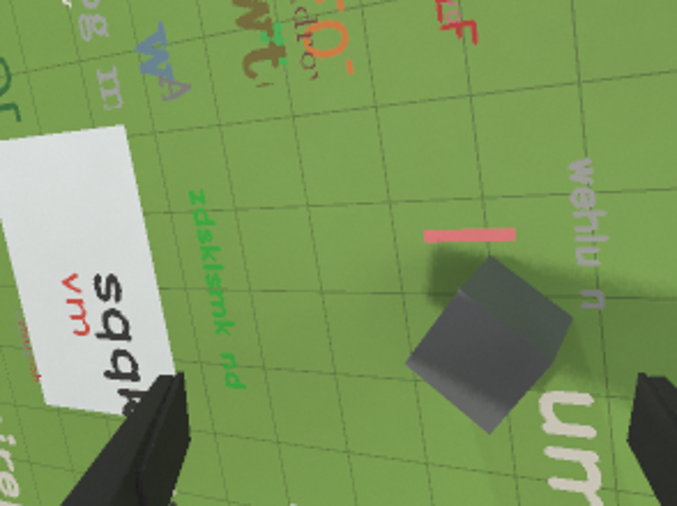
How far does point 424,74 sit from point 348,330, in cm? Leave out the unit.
8.4
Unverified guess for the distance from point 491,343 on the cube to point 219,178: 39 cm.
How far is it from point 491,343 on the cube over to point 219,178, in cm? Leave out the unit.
10.7
